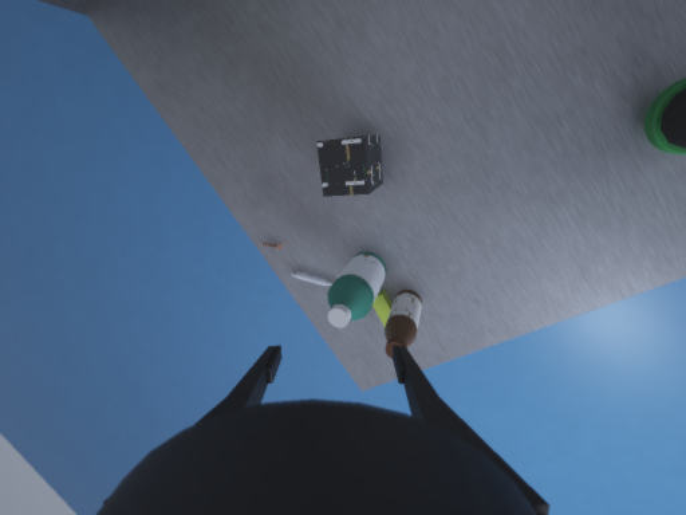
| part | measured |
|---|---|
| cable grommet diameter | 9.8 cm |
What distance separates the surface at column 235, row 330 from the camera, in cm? approximately 170.7 cm
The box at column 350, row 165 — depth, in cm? approximately 44.3 cm
